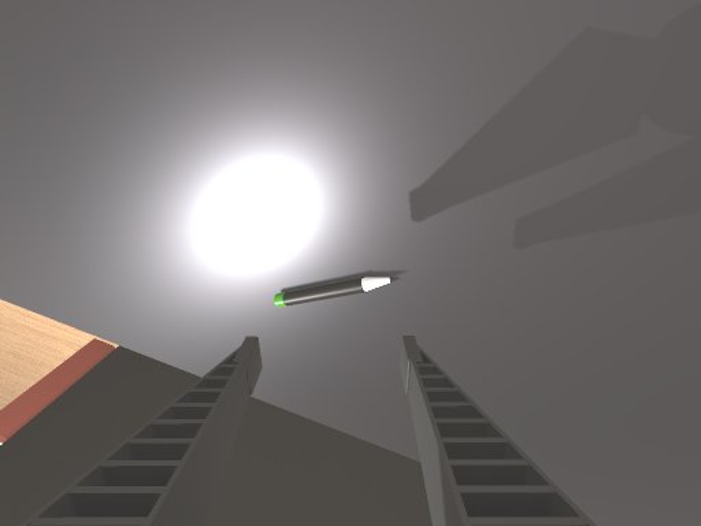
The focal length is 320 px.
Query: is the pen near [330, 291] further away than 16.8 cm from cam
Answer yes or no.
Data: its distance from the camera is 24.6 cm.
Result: Yes.
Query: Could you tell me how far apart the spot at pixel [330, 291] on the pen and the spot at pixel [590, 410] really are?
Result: I get 22.8 cm.
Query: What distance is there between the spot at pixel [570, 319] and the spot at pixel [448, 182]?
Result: Straight line: 12.8 cm.
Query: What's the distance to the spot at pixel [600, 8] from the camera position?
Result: That's 13.6 cm.
